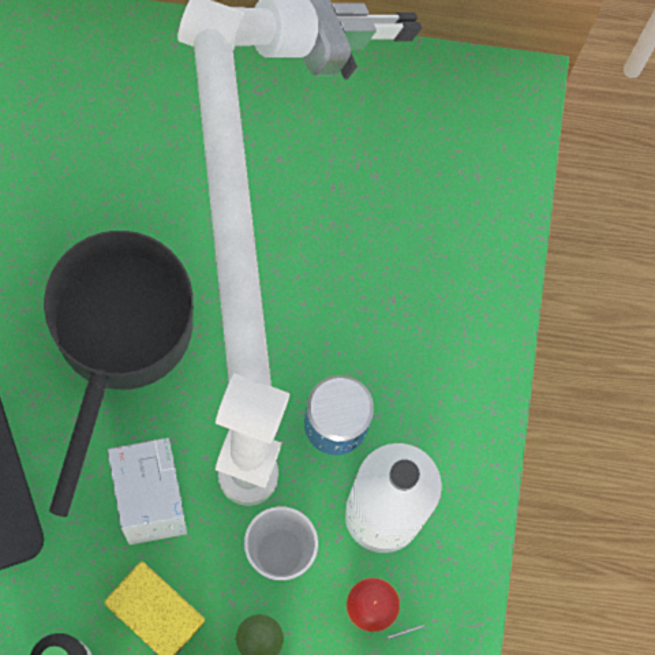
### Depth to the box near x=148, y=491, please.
Roughly 2.11 metres from the viewpoint.

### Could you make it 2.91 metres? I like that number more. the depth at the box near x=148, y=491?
2.11 metres.

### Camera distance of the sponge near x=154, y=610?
2.2 metres, roughly.

